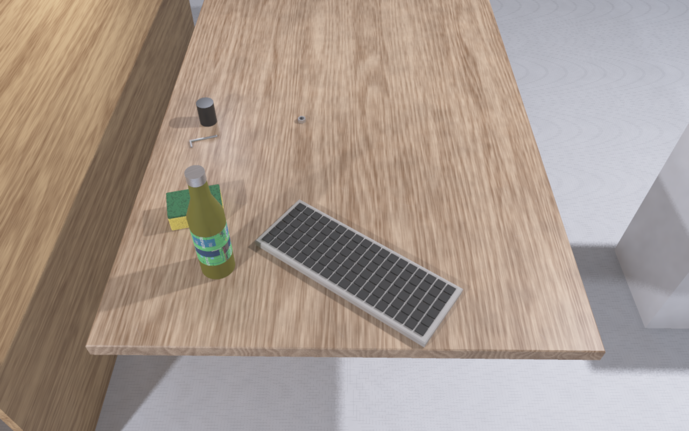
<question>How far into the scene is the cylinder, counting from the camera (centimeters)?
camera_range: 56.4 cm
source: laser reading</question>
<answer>56.4 cm.</answer>
